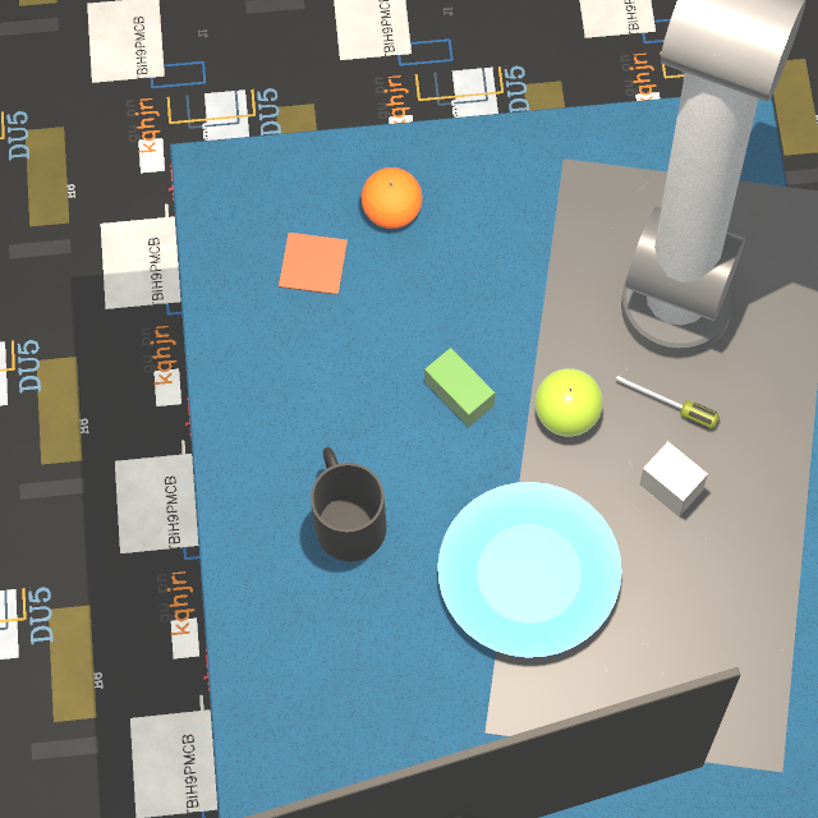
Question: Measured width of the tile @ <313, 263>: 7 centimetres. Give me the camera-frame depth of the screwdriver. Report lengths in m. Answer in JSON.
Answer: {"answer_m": 2.87}

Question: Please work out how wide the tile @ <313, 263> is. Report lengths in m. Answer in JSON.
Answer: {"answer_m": 0.07}

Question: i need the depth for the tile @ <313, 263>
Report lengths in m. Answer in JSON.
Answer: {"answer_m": 2.95}

